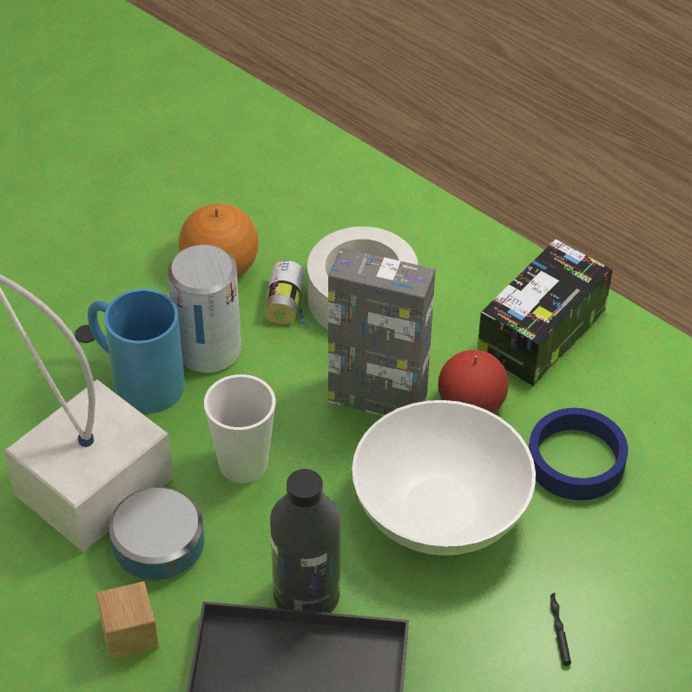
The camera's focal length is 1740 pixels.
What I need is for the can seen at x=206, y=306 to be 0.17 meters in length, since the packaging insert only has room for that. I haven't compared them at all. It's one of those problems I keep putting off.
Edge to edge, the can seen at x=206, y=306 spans 0.06 meters.
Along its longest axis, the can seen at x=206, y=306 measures 0.13 meters.
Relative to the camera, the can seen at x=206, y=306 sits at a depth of 1.65 meters.
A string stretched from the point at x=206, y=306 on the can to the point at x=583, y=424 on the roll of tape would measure 0.38 meters.
